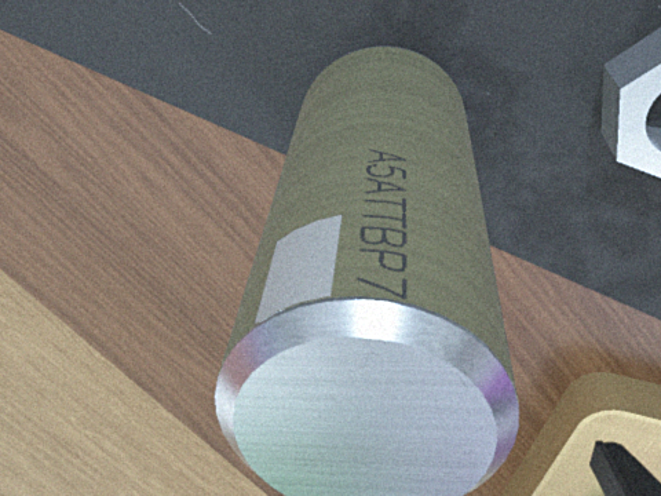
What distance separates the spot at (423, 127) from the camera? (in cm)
16.9 cm.
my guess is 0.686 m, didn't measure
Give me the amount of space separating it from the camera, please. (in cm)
16.9 cm.
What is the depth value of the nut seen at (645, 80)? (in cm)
19.8 cm.
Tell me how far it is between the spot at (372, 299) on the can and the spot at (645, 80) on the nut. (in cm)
13 cm.
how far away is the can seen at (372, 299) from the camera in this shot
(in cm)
11 cm.
